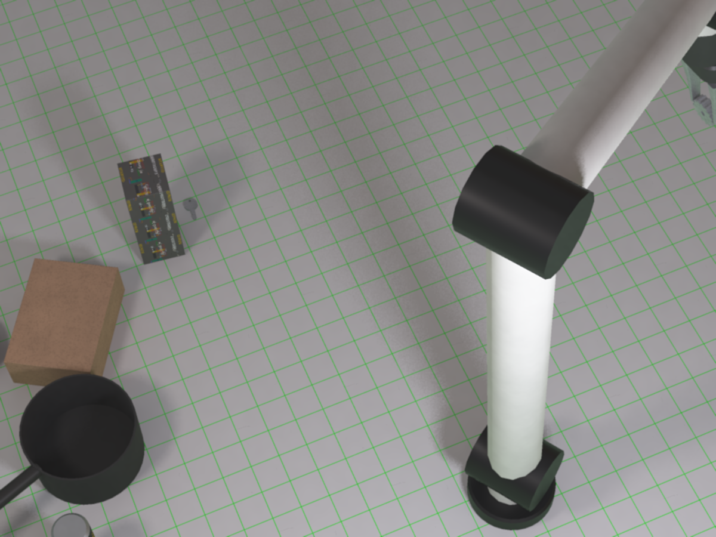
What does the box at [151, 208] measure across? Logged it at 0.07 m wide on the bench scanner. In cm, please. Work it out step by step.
Actual size = 7.0 cm (as stated)
Answer: 7.0 cm
